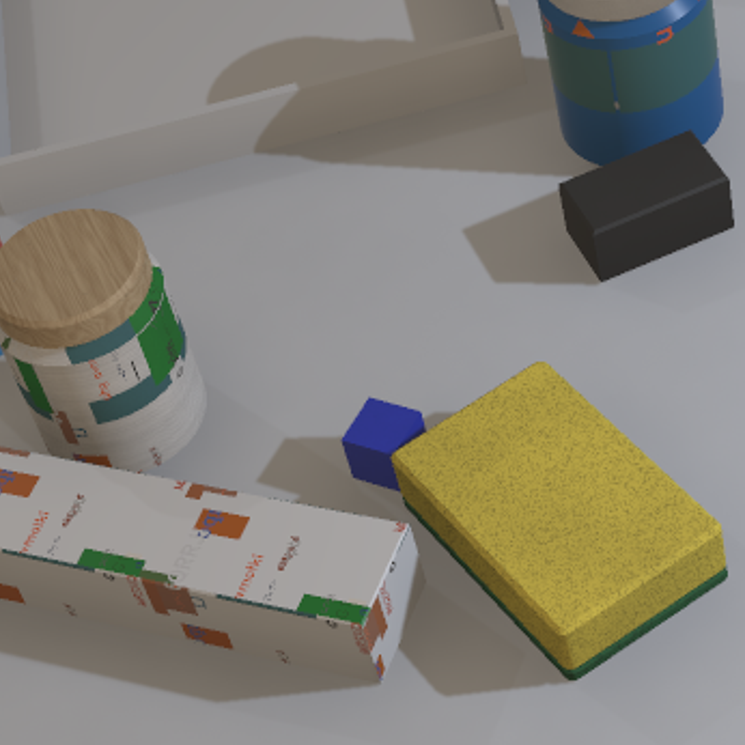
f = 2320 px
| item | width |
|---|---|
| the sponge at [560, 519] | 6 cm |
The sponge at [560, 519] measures 6 cm across.
